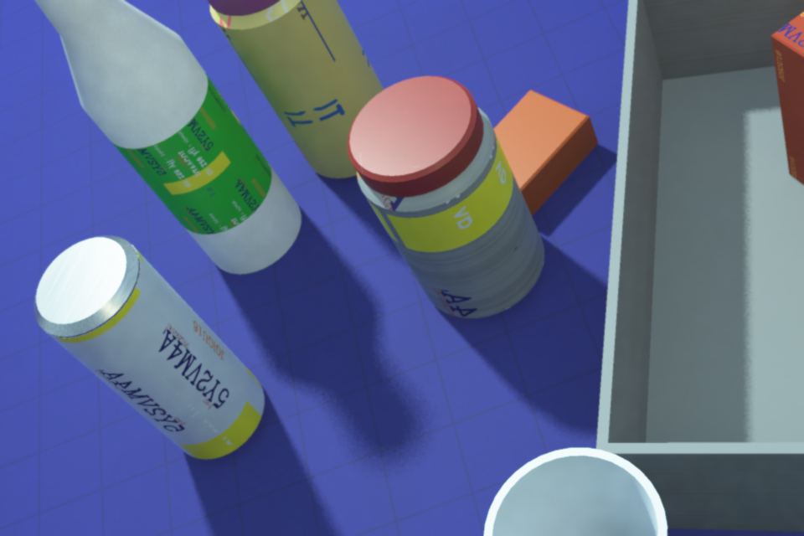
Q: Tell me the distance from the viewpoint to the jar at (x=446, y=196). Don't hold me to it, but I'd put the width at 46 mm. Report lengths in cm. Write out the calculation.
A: Actual size ≈ 6.4 cm
Edge pixels: (385, 229), (509, 167)
Size in the image = √((509 - 385)² + (229 - 167)²) = 139 px
Focal length ≈ 1120 px
Depth = focal length × actual size / size in the image = 1120 × 6.4 / 139 = 51.6 cm
